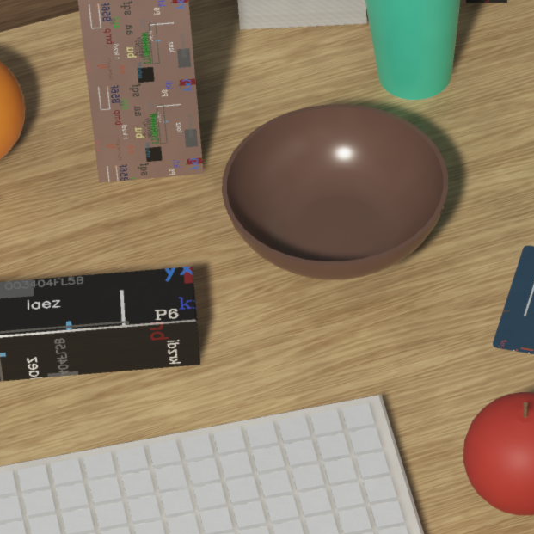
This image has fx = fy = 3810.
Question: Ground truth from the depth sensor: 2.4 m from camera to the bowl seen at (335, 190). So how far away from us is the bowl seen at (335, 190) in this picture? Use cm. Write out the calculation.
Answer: Depth: about 240.0 cm, as given
No estimate is needed, so the answer is 240.0 cm.
